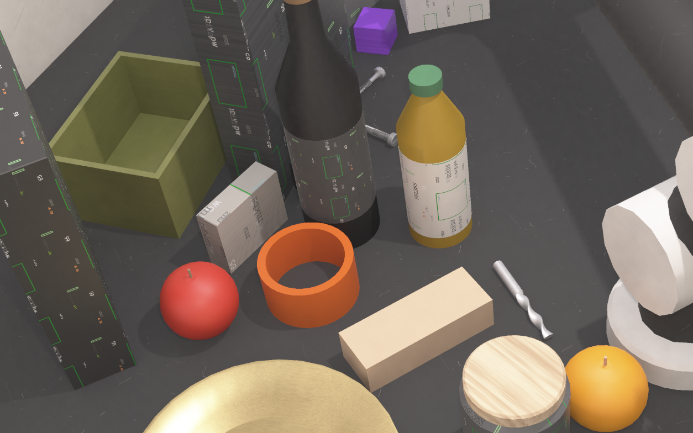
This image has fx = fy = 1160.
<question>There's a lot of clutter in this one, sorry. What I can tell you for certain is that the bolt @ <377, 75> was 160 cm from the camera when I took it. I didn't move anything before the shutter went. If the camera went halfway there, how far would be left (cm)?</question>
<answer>80</answer>
